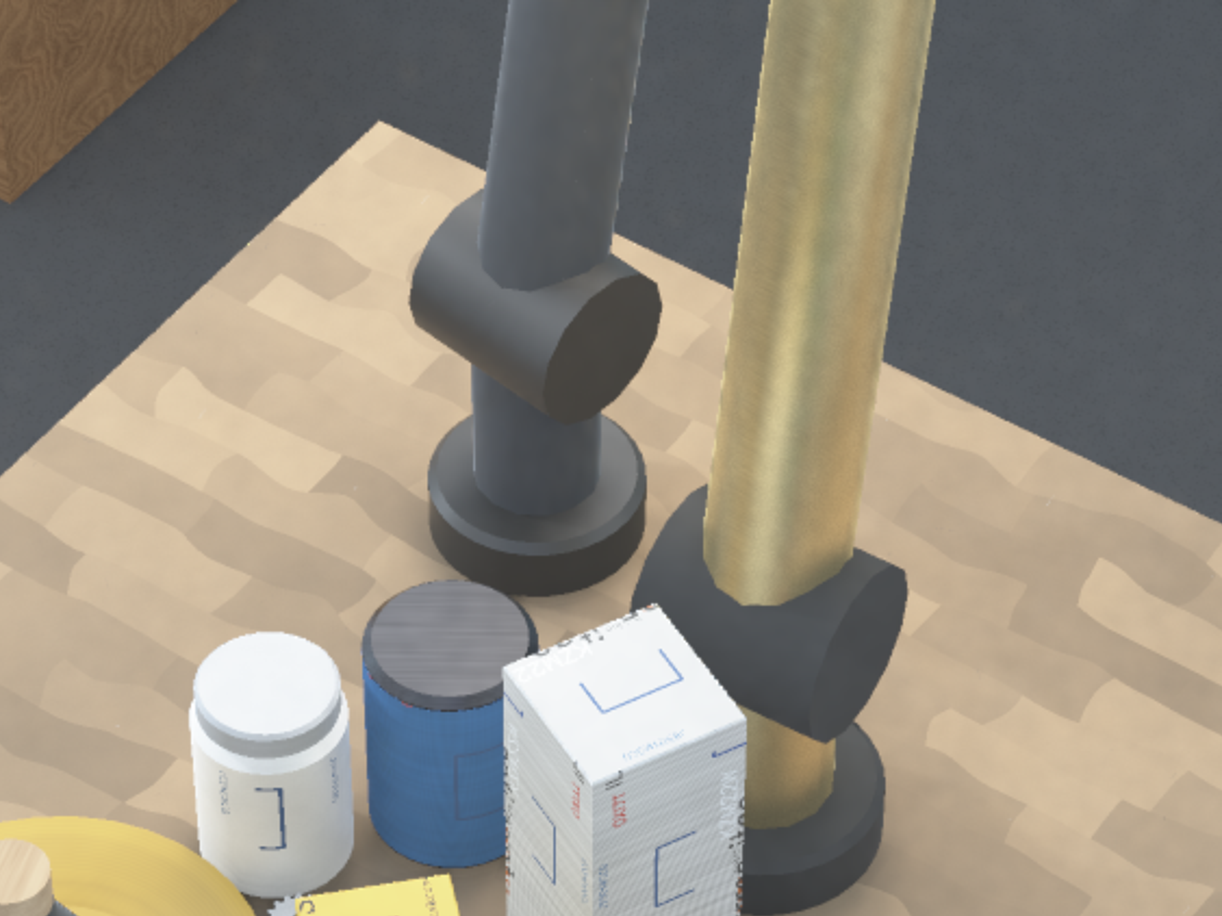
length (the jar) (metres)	0.1
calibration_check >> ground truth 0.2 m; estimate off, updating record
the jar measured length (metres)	0.2
